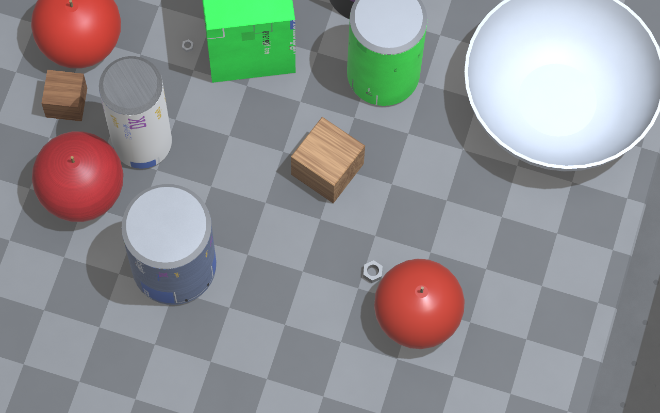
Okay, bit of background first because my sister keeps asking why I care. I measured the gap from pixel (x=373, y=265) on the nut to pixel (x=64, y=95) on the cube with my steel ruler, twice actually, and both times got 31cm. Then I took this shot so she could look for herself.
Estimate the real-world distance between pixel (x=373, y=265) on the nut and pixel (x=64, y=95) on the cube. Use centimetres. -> A straight line from pixel (x=373, y=265) on the nut to pixel (x=64, y=95) on the cube would be 31cm long.
